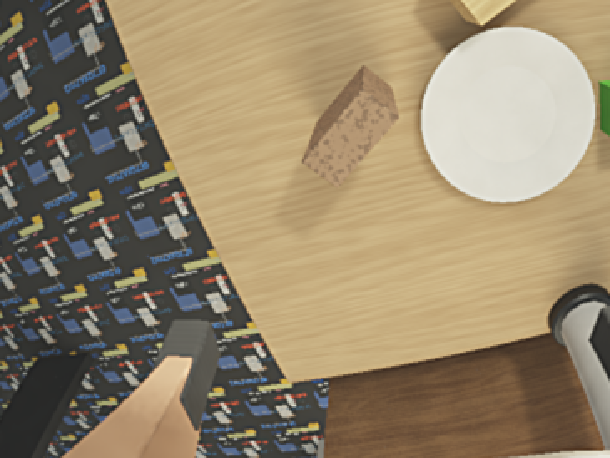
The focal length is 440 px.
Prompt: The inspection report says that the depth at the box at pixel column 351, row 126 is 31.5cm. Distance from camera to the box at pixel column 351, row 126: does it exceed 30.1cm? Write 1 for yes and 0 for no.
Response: 1

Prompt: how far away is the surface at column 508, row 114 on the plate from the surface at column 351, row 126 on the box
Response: around 18.4cm

